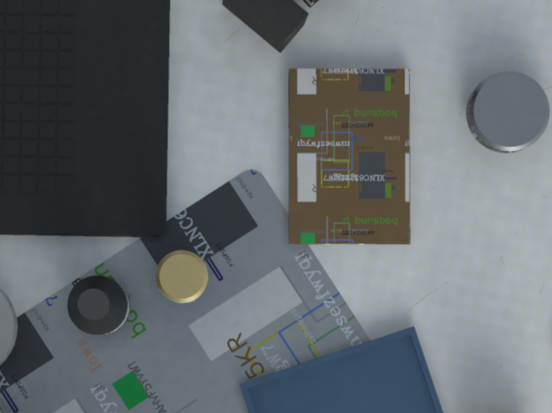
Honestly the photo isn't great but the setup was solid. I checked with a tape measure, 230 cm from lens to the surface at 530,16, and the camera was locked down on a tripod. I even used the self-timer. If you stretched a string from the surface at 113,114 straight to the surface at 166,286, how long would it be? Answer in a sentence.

It comes to 23 cm.

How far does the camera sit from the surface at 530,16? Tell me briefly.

230 cm from the camera.

